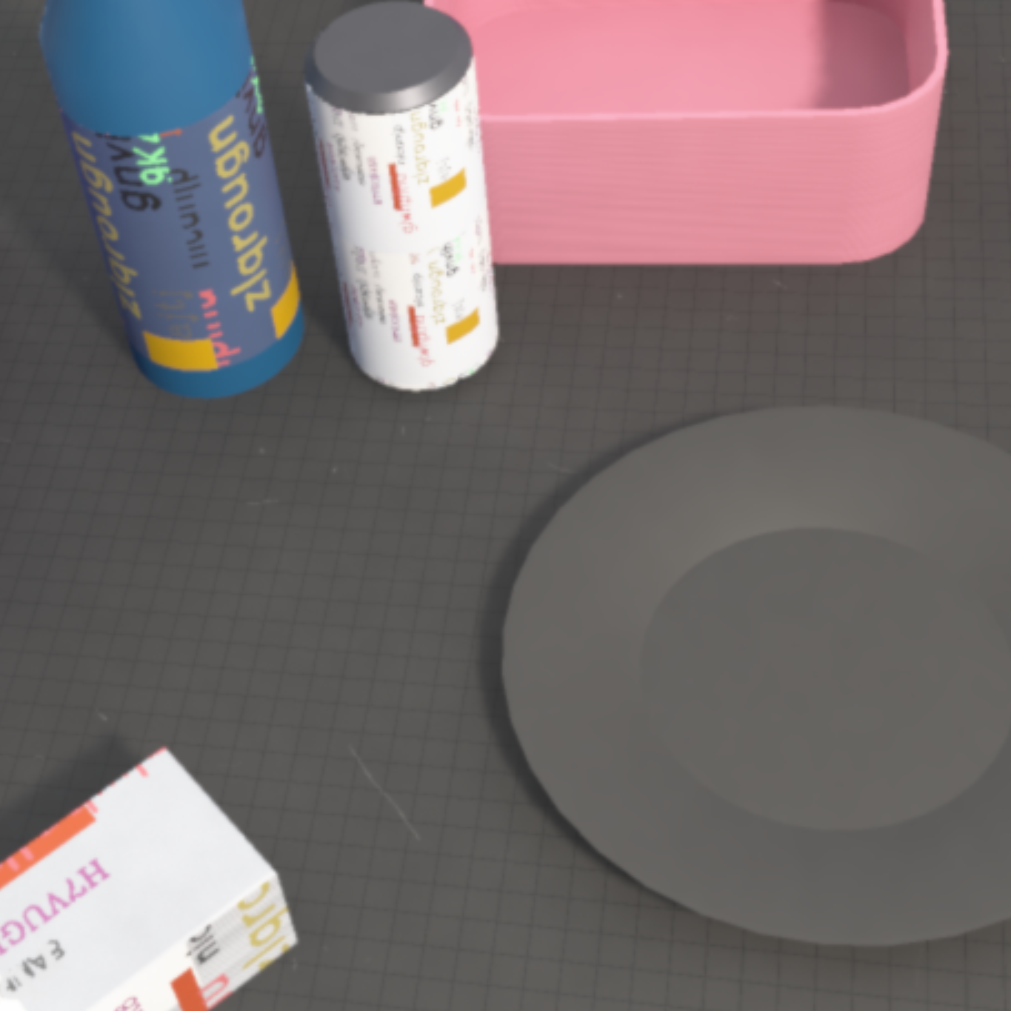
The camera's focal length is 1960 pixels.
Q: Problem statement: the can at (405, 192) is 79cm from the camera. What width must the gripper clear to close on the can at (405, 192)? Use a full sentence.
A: In reality, the can at (405, 192) is 6.4cm wide.
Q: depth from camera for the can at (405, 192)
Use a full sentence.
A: The scene depth at the can at (405, 192) is 79cm.
